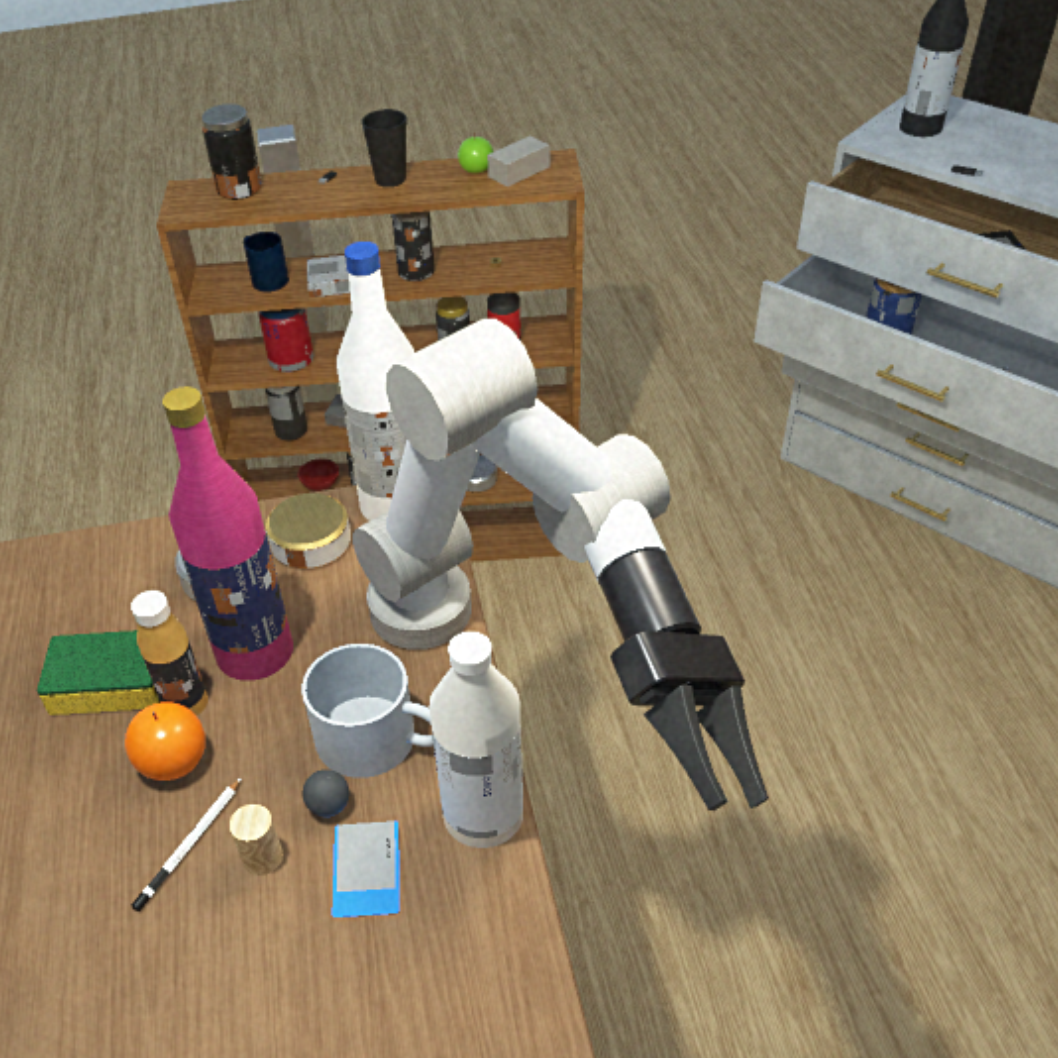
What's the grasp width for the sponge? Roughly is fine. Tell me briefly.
Something like 0.1 m.
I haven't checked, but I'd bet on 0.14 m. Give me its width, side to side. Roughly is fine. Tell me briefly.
Somewhere near 0.1 m.
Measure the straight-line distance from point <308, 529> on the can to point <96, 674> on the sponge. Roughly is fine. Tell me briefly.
About 0.26 m, straight-line.
